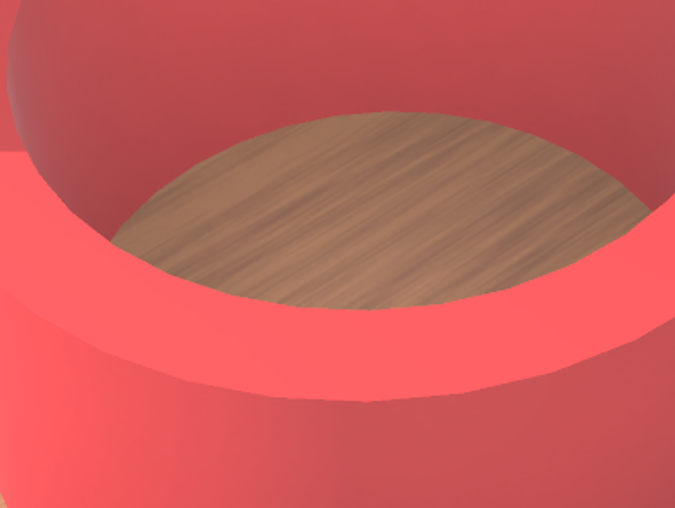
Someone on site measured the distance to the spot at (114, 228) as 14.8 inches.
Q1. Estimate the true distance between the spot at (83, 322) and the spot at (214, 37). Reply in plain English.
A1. I get 3.8 inches.

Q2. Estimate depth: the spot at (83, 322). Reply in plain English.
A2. It's 11.2 inches away.

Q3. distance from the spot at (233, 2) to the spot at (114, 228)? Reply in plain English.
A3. I get 1.6 inches.

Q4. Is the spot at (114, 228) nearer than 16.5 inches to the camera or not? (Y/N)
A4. Y

